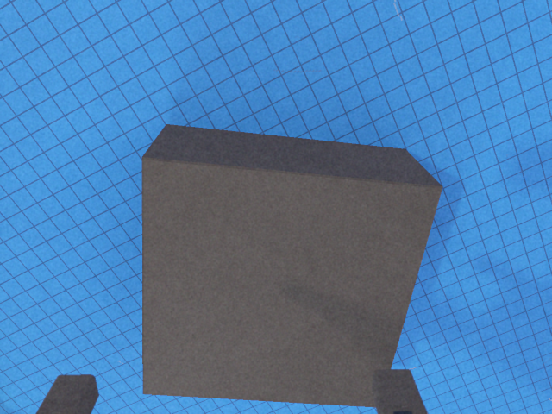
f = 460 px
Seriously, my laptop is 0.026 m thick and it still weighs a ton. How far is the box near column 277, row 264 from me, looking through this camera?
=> It's about 0.21 m away.
